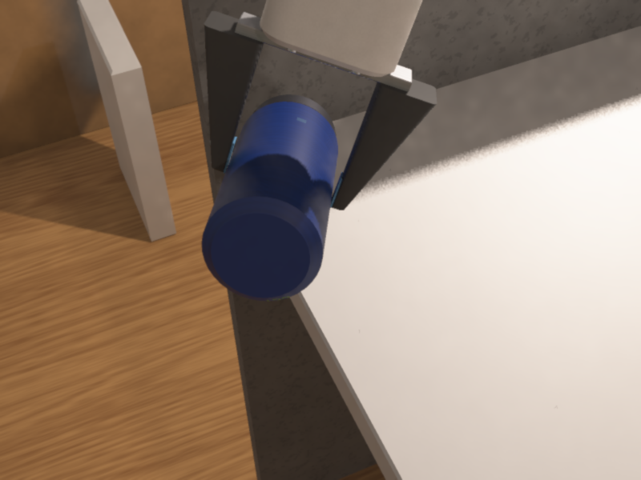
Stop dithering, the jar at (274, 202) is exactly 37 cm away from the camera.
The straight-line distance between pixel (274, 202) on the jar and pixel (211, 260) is 3.8 cm.
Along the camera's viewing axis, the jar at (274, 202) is 37 cm out.
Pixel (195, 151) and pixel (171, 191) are 8.7 cm apart.
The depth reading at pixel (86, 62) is 130.7 cm.
